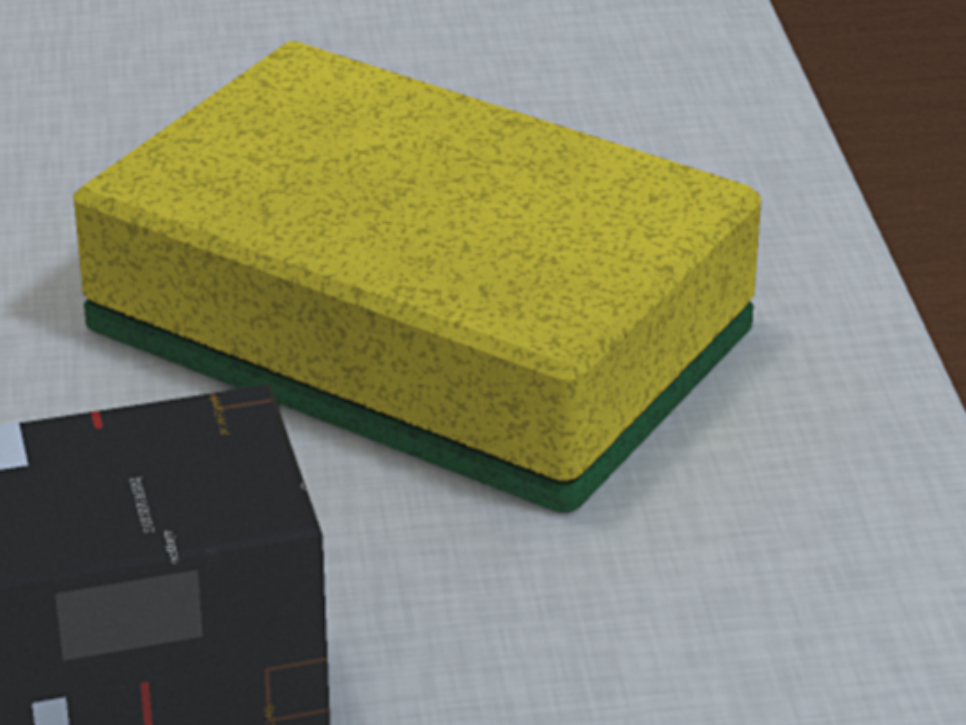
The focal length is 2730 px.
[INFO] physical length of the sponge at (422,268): 11.2 centimeters
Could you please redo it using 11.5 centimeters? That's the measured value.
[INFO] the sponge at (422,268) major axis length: 11.5 centimeters
